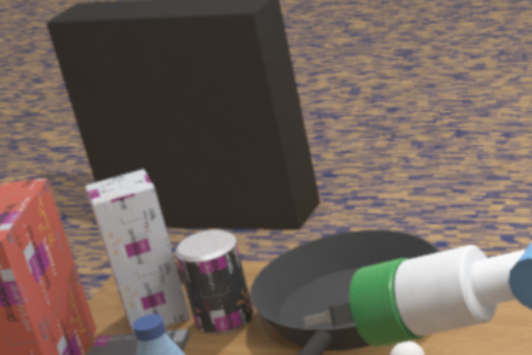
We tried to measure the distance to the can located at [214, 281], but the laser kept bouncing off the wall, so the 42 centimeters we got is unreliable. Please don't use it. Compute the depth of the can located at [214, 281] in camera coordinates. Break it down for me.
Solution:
Real size ≈ 12.6 cm
Opposite edges: (202, 232), (227, 332)
Size in the image = sqrt((227 - 202)^2 + (332 - 232)^2) = 103 px
Focal length ≈ 1210 px
Depth = focal length * real size / size in the image = 1210 * 12.6 / 103 = 148.0 cm
